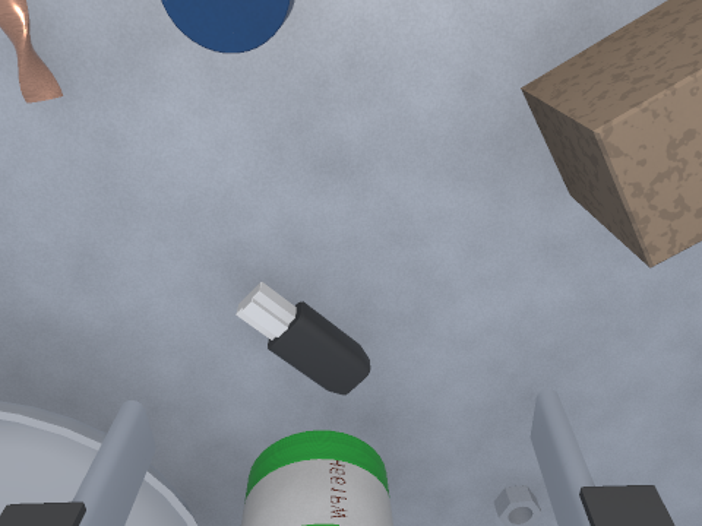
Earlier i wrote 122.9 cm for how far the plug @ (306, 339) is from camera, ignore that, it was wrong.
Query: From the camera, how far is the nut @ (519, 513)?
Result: 24.6 cm
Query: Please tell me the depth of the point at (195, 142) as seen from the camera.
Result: 17.4 cm
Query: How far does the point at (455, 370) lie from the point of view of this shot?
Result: 21.5 cm
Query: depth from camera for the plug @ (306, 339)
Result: 19 cm
